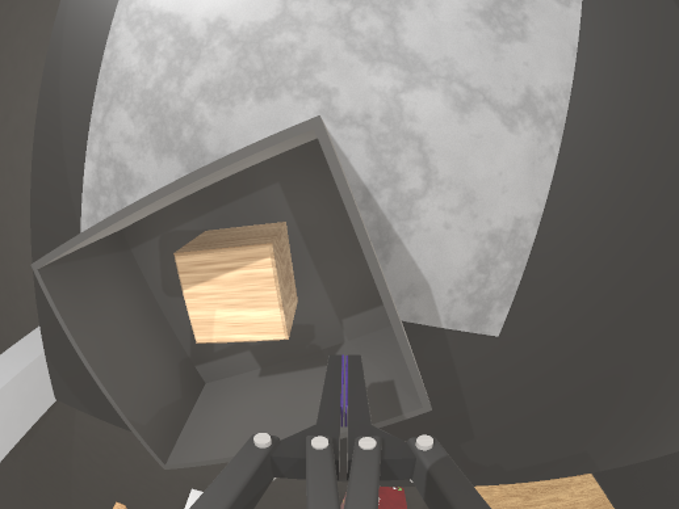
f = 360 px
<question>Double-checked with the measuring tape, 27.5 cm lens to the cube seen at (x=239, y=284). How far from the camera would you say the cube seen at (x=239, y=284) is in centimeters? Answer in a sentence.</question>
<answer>The camera is 27.5 cm from the cube seen at (x=239, y=284).</answer>
